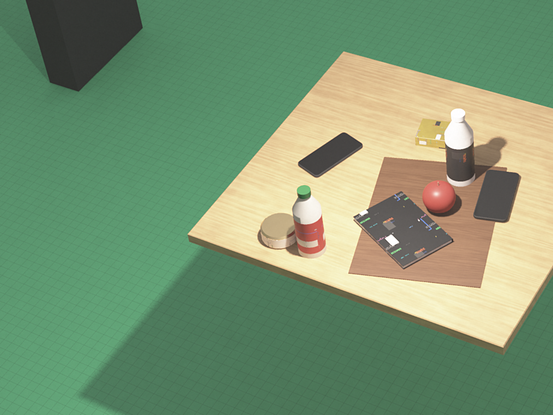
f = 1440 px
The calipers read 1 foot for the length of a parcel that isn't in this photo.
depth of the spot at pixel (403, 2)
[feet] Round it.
Roughly 17 feet
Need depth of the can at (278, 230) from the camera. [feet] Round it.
Roughly 10 feet
